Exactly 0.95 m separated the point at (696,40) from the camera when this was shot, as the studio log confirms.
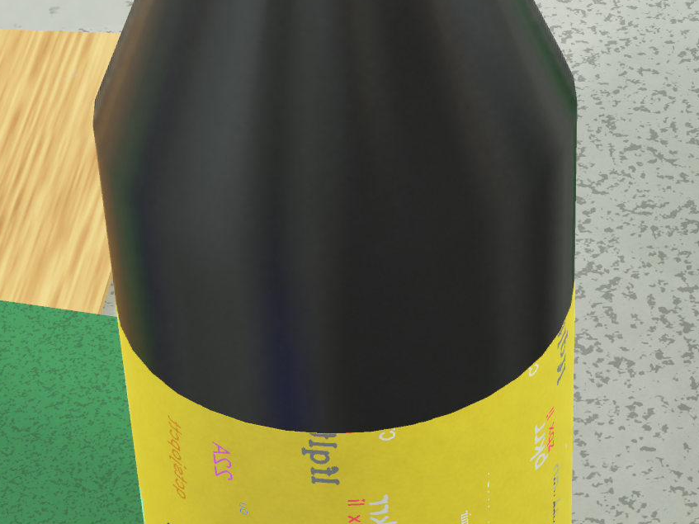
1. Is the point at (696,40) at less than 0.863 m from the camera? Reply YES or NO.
NO
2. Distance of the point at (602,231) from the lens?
It's 0.867 m away.
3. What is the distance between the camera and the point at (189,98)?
The depth is 0.491 m.
